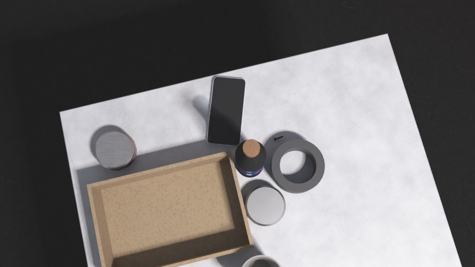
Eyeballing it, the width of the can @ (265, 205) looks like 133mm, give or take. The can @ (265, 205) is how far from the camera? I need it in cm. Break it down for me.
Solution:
Physical size ~ 8.4 cm
Endpoints: (245, 205), (285, 205)
Apparent size = 285 - 245 = 40 px
Focal length ~ 500 px
Depth = focal length * physical size / apparent size = 500 * 8.4 / 40 = 105.0 cm
